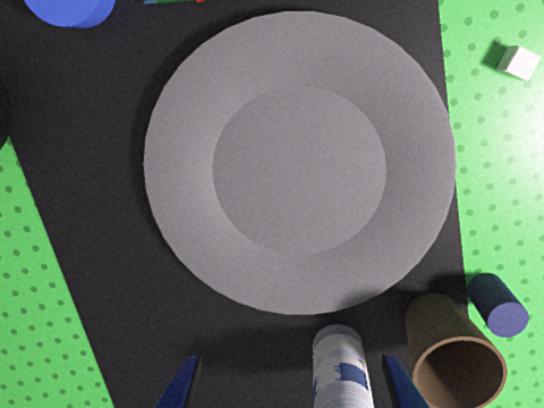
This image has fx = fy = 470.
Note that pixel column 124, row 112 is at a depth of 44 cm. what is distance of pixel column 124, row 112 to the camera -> 44 cm.
